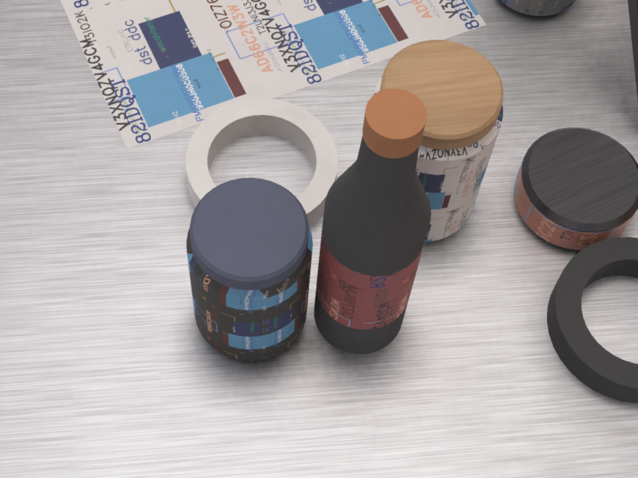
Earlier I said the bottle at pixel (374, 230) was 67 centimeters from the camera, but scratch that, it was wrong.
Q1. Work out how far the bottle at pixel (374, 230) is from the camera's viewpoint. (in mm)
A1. roughly 587 mm

